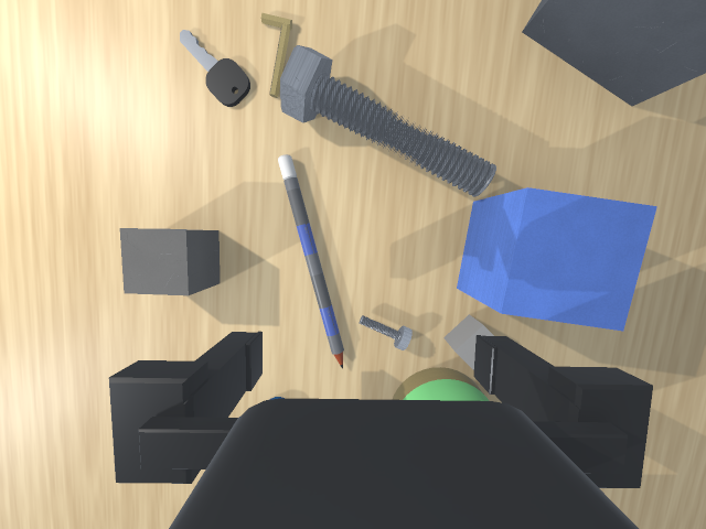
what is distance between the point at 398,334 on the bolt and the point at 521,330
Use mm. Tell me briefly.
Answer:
Straight line: 81mm.
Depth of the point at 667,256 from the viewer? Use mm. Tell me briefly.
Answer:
Its depth is about 173mm.
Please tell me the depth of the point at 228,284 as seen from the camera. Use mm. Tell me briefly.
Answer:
It's about 179mm away.
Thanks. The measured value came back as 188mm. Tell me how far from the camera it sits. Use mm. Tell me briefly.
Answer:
188mm, as you mentioned.
